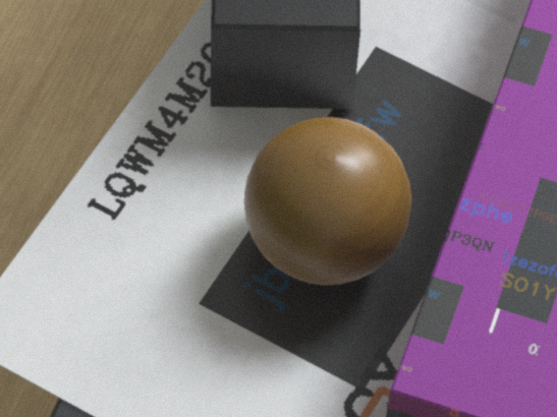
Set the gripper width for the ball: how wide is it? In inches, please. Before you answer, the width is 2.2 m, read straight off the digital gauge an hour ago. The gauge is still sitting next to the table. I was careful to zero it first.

About 2.2 inches, going by the photo. Is 2.2 m a typo?

